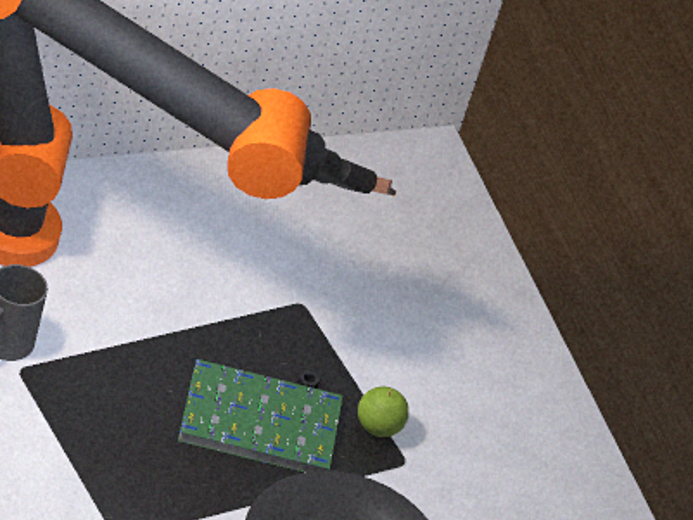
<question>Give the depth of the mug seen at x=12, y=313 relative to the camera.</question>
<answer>Somewhere near 4.93 m.</answer>
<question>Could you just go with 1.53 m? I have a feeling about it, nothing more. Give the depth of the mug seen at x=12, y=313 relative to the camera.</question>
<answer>The depth is 4.93 m.</answer>
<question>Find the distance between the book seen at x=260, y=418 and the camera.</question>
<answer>Estimated at 4.99 m.</answer>
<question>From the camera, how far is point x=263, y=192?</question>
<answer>Approximately 4.84 m.</answer>
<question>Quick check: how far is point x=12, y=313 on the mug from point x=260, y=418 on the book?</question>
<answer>Looks like 0.36 m.</answer>
